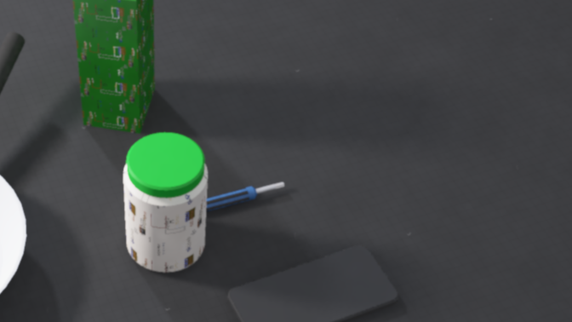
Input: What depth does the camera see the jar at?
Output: 94.6 centimetres
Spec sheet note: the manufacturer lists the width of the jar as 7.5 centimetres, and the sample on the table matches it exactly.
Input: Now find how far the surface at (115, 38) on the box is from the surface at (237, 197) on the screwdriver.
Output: 20.4 centimetres
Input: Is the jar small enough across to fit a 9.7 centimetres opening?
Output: Yes
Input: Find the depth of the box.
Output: 105.4 centimetres
